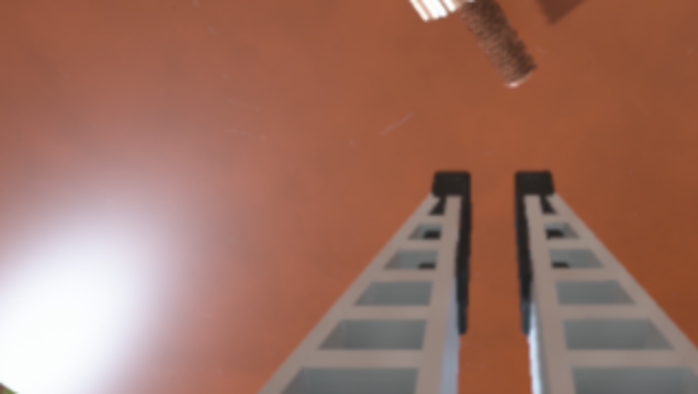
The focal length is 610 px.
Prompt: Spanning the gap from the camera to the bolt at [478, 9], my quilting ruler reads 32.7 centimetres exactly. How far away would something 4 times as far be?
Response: That would be 130.8 centimetres.

